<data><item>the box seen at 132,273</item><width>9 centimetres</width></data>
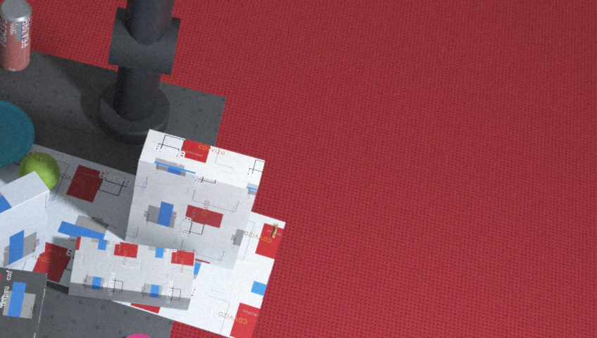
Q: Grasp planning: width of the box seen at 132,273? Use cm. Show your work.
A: True size = 9.0 cm (given)
No estimate is needed, so the answer is 9.0 cm.
